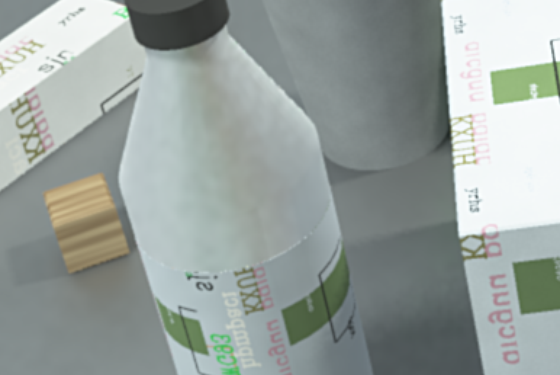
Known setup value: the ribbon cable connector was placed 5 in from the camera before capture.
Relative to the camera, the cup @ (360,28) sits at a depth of 29.3 in.
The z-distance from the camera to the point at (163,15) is 20.6 in.
